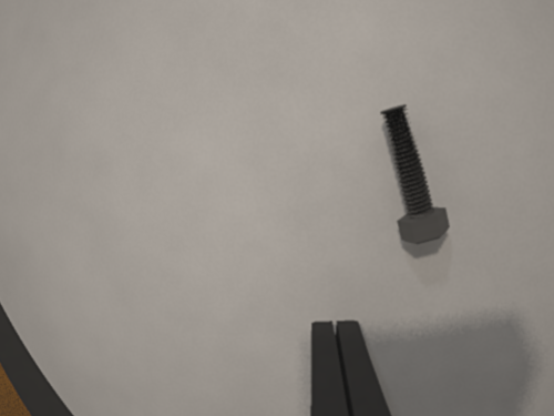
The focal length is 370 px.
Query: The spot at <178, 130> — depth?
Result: The camera is separated from the spot at <178, 130> by 89mm.
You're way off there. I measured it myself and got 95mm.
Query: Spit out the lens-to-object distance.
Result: Along the camera's viewing axis, the spot at <178, 130> is 95mm out.
